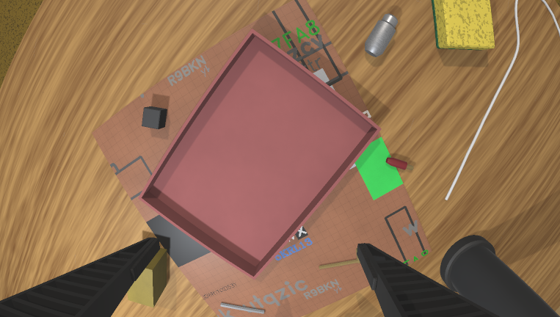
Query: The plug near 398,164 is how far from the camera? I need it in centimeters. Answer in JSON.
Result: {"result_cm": 36.3}
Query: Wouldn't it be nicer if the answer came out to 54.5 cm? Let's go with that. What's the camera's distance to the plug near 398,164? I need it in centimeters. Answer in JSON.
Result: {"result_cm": 36.3}
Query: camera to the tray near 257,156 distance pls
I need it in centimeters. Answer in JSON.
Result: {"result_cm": 37.3}
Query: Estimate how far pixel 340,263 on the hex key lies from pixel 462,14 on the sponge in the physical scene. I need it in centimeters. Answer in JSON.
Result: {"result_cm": 34.7}
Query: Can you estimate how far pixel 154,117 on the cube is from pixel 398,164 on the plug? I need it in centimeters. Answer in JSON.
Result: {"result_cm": 29.3}
